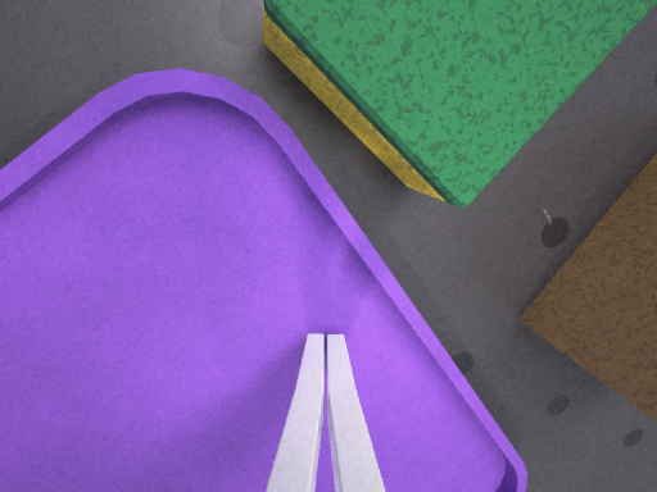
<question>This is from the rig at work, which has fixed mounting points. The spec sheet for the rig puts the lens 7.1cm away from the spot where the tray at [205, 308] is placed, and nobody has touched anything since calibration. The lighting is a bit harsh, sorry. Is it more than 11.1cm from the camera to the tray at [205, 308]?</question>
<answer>No.</answer>
